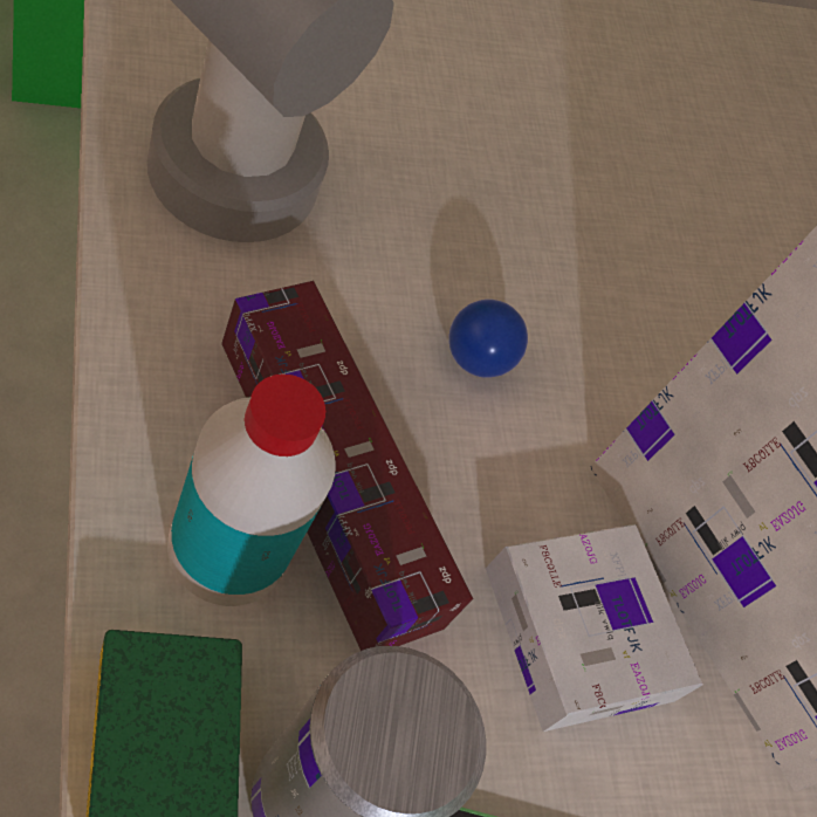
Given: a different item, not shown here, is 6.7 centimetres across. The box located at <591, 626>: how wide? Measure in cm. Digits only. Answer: 7.9
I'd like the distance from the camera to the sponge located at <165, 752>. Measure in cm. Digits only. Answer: 49.6
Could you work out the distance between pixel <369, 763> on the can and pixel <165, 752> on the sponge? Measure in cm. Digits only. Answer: 11.5
